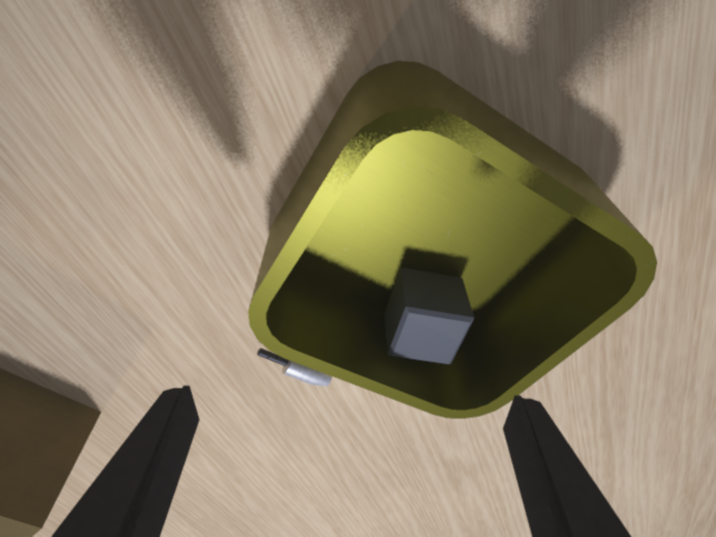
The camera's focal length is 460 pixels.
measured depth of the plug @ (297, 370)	0.198 m
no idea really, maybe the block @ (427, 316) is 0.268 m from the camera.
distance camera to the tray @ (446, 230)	0.162 m
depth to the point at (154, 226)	0.164 m
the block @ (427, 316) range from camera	0.154 m
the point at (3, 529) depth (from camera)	0.187 m
